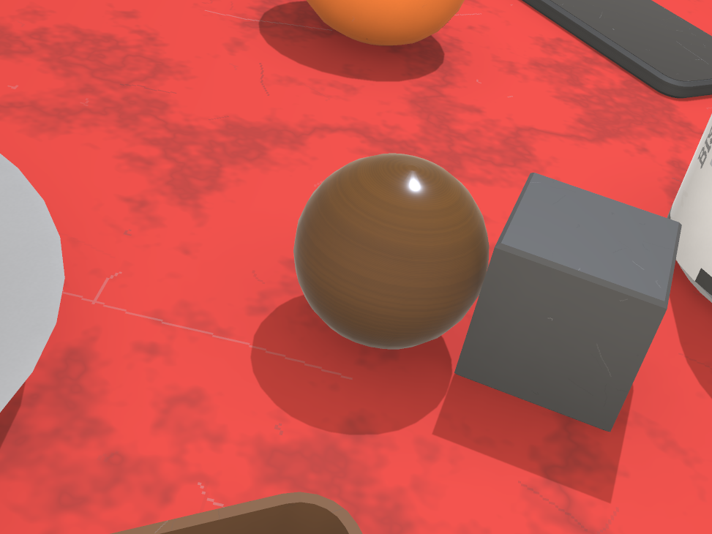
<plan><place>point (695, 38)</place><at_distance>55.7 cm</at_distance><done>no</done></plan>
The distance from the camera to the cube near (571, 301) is 24.2 cm.
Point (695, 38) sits 49.5 cm from the camera.
